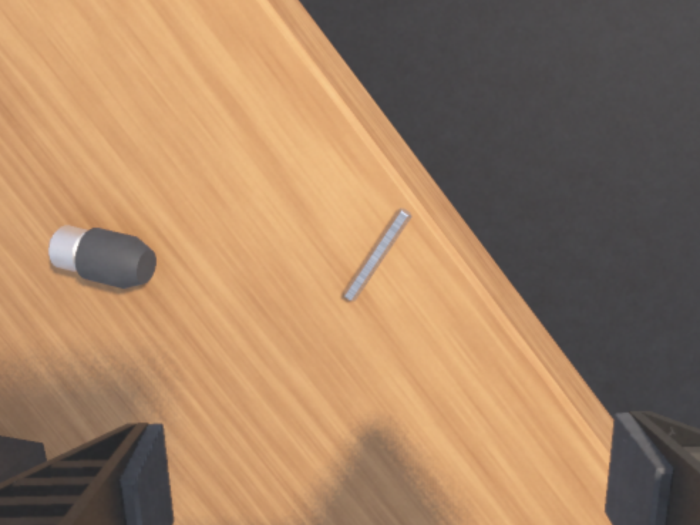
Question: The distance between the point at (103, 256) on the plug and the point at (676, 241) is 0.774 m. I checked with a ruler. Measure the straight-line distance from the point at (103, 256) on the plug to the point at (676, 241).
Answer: 0.774 m

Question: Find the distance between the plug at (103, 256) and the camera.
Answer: 0.234 m

